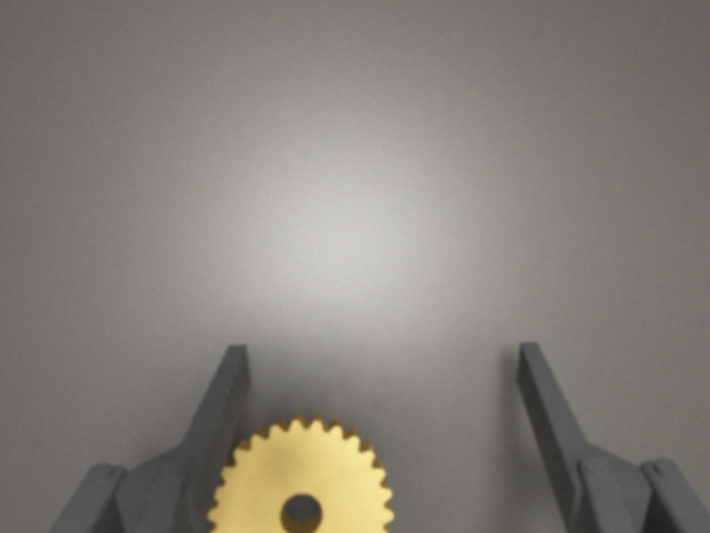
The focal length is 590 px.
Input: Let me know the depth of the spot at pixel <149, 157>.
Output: 19.5 cm or so.
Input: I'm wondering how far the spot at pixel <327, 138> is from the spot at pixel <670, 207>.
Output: Around 12.5 cm.
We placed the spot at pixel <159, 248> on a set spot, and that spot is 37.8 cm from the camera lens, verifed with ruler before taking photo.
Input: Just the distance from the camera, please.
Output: 37.8 cm, going by the figure you gave.
